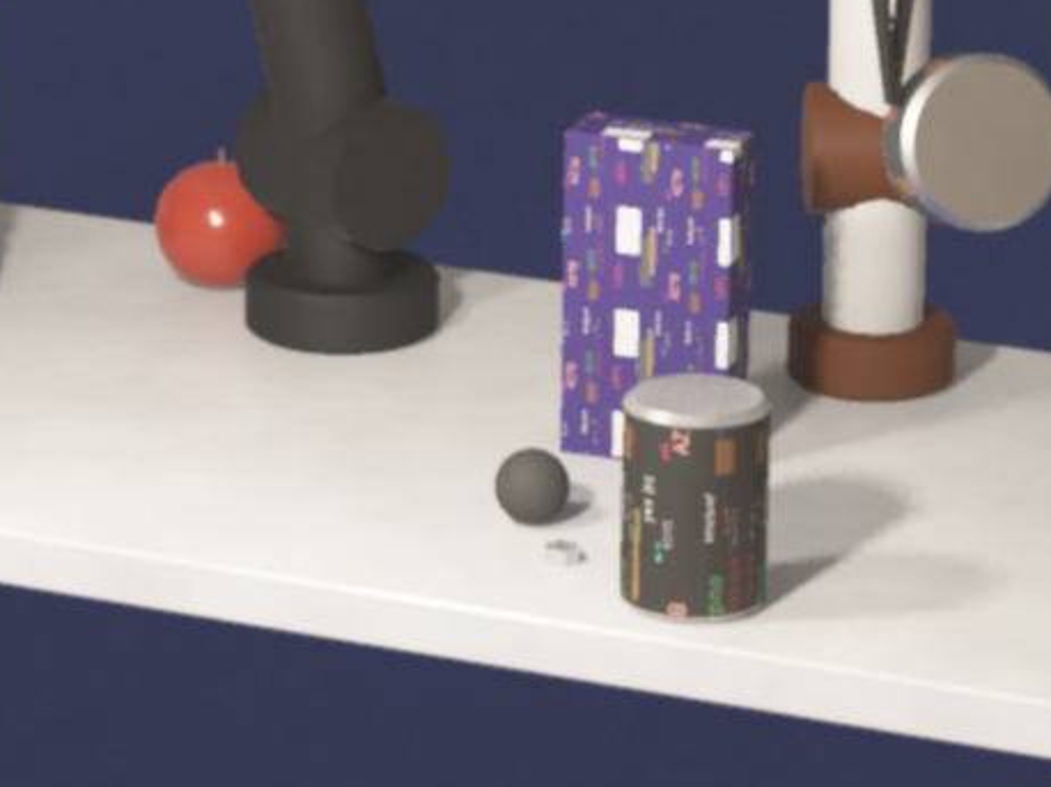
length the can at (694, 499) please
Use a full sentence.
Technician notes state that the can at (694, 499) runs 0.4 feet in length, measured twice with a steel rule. The longest visible dimension of the can at (694, 499) is 0.4 feet.
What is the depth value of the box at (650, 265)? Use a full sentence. Relative to the camera, the box at (650, 265) sits at a depth of 11.3 feet.
